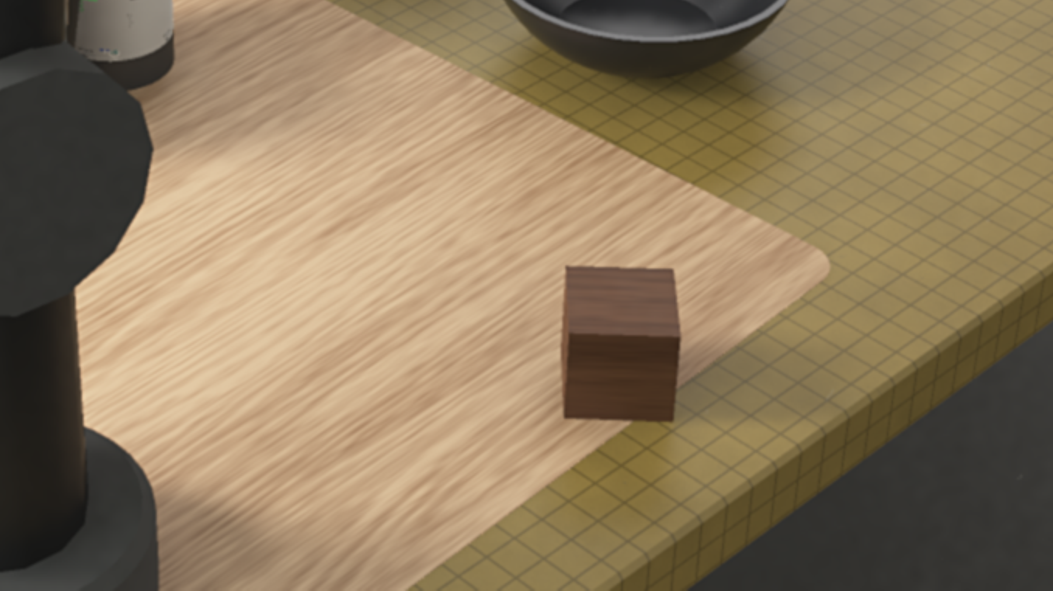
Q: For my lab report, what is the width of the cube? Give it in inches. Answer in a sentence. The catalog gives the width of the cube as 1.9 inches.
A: It's 1.9 inches, as stated.
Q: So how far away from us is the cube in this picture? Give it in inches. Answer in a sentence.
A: The depth is 42.2 inches.
